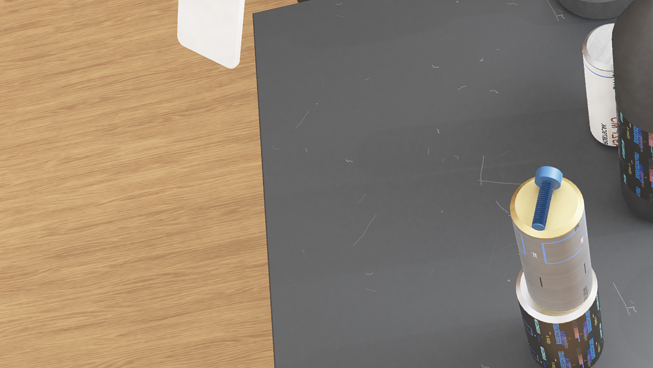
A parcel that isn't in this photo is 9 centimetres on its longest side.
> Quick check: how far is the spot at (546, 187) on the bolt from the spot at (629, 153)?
21.8 centimetres.
